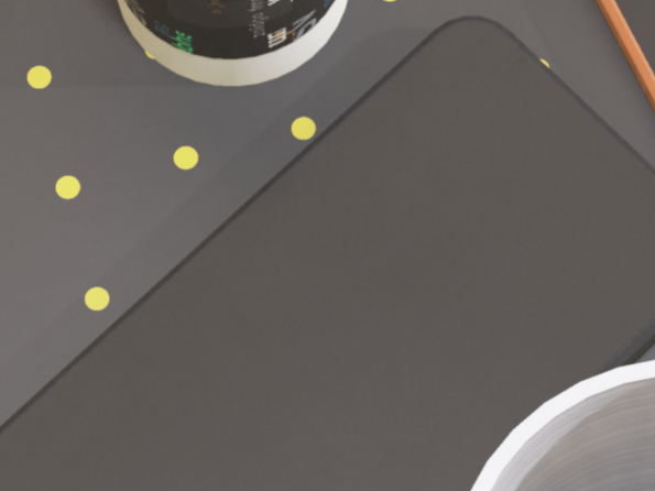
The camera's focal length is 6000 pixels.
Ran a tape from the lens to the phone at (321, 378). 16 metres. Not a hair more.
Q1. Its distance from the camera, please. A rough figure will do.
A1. Roughly 1.15 metres. The 16 metres figure must have the wrong number or unit.

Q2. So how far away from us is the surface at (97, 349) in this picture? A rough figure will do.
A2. It's roughly 1.16 metres from the lens.

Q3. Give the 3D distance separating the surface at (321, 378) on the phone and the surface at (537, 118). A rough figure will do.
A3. They're about 0.07 metres apart.

